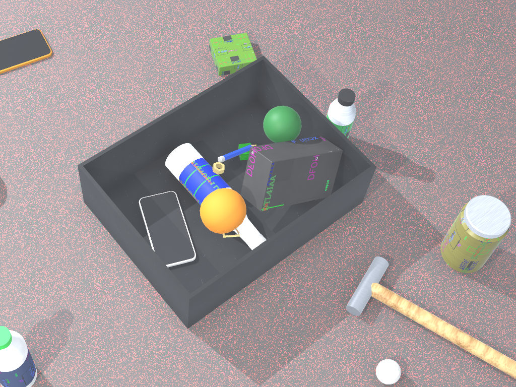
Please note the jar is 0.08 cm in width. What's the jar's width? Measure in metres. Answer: It looks closer to 0.08 m, so I'd double-check that 0.08 cm.
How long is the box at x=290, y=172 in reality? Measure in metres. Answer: Approximately 0.17 m.
